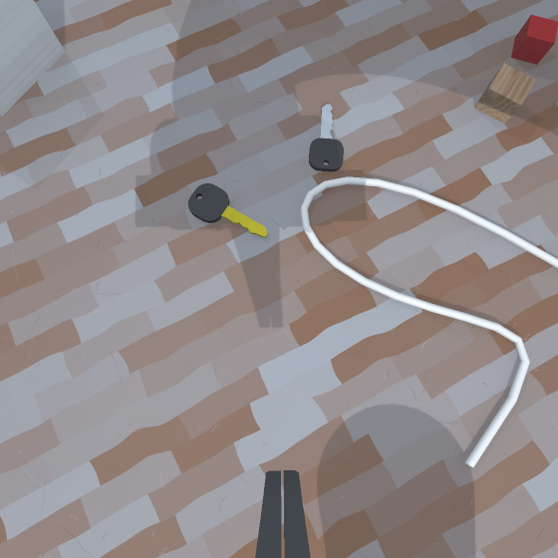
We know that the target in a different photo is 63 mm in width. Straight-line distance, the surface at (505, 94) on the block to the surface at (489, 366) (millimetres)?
165
